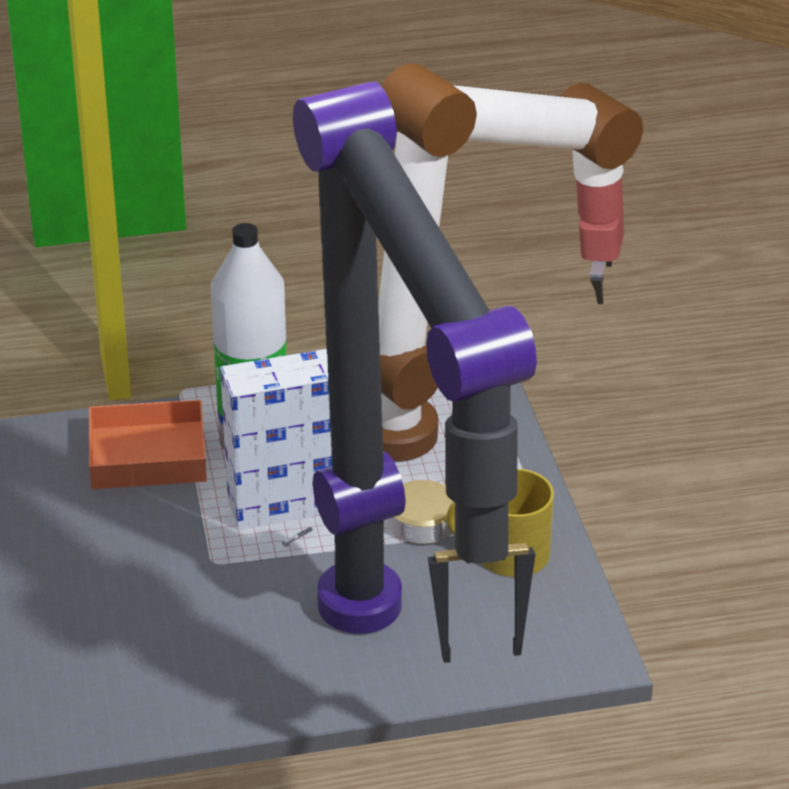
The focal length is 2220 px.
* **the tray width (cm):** 14
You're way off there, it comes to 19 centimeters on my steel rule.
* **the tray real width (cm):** 19
